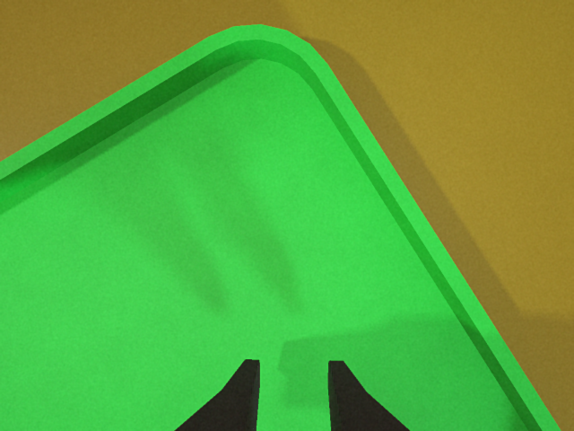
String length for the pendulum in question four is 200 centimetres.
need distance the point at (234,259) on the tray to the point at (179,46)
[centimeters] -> 8.4 centimetres.
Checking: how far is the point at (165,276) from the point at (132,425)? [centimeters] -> 5.4 centimetres.
